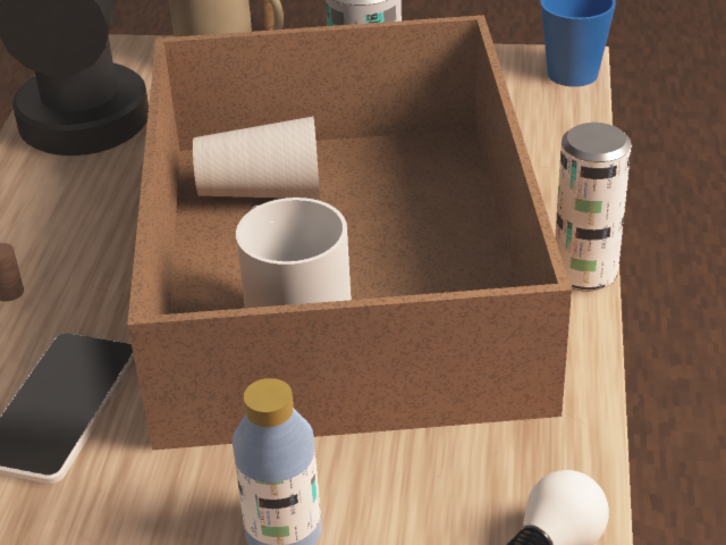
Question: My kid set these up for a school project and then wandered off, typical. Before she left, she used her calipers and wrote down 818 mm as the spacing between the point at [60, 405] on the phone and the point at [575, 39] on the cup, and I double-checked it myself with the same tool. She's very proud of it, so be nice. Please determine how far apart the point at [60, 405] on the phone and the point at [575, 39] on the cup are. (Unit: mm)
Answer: 818 mm.

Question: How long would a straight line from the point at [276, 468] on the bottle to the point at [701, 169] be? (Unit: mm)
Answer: Around 2164 mm.

